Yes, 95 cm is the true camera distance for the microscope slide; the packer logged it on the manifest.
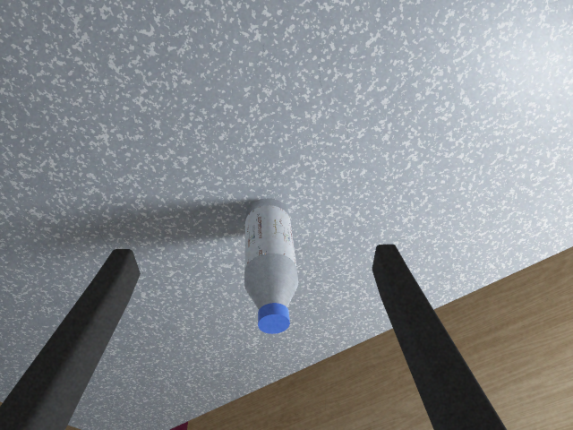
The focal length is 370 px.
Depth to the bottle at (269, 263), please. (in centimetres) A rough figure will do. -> approximately 37 cm
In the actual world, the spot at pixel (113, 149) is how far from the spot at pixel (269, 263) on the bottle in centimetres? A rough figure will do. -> approximately 21 cm
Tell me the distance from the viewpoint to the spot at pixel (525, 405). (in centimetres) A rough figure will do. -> approximately 61 cm
